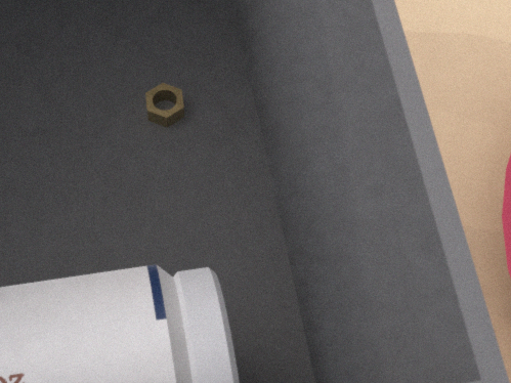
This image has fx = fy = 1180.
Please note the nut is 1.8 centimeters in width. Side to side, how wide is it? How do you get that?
Physical span = 1.8 cm (given)
Answer: 1.8 cm
